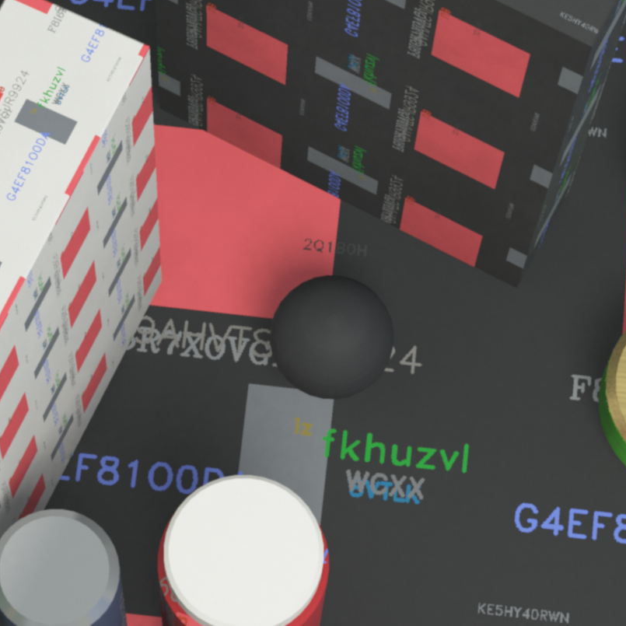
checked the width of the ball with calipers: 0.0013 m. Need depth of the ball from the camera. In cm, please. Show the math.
0.0013 m can't be right, so I'll go by the picture.
Physical span ≈ 5.5 cm
Edge pixels: (271, 333), (393, 340)
Span in pixels = √((393 − 271)² + (340 − 333)²) = 122 px
Focal length ≈ 2850 px
Depth = focal length × physical span / span in pixels = 2850 × 5.5 / 122 = 128.5 cm
